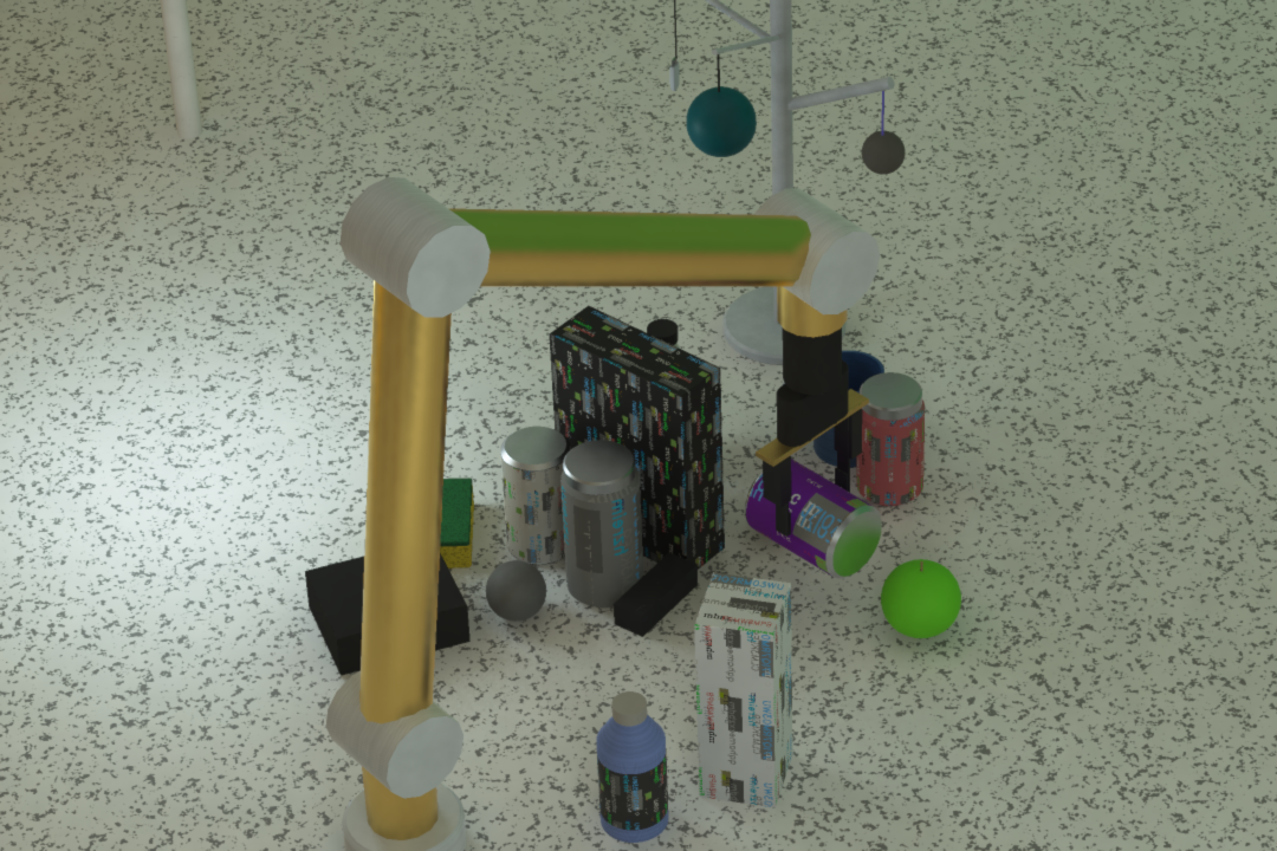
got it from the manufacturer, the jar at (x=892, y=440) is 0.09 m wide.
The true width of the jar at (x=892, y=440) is 0.09 m.
